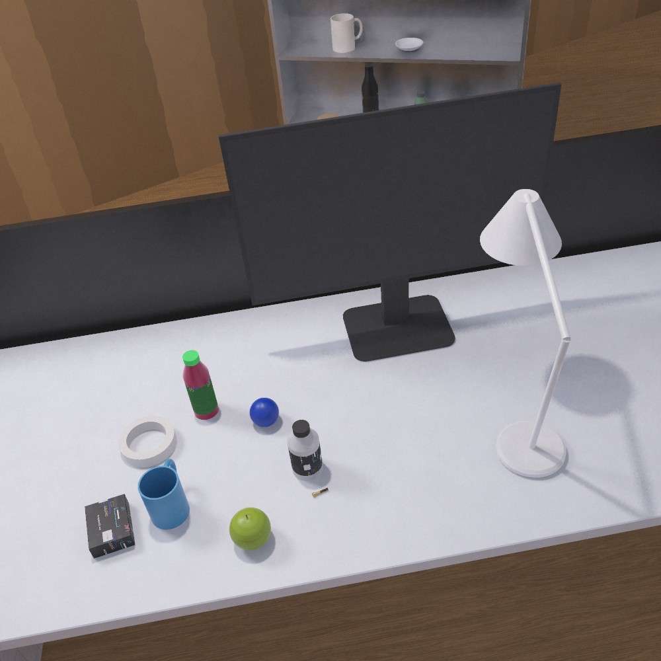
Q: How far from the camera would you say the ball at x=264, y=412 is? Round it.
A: 135 centimetres.
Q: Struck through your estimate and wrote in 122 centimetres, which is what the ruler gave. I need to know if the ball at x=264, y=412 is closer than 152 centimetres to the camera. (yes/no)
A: Yes.
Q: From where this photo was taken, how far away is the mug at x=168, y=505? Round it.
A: 108 centimetres.
